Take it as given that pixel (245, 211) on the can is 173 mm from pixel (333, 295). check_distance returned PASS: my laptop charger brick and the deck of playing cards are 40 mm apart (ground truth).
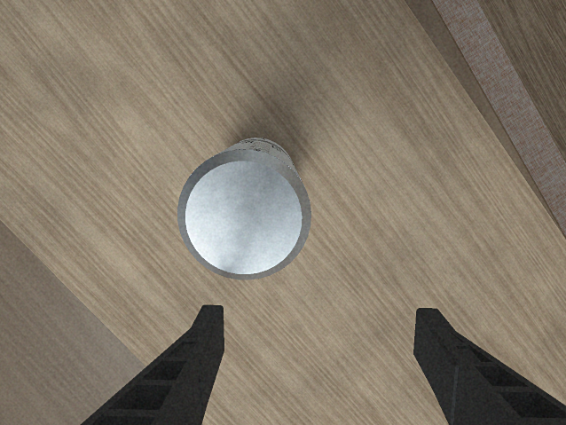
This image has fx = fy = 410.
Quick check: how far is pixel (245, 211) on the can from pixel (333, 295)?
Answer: No need to estimate: it's 173 mm.
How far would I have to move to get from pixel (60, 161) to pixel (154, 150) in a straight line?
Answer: 66 mm
